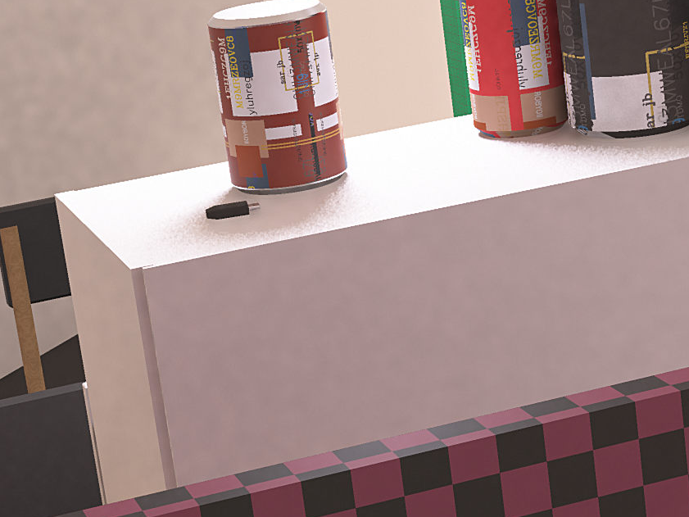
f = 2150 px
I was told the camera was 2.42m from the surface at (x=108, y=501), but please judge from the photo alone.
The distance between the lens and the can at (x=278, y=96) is 1.3m.
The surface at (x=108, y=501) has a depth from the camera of 1.45m.
